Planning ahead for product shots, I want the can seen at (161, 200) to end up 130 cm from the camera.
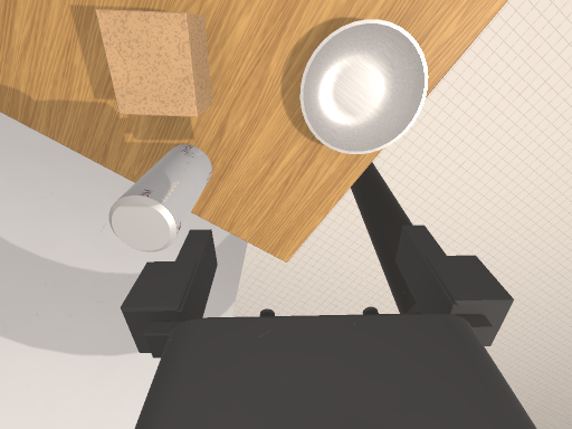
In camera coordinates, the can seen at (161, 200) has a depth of 23.7 cm.
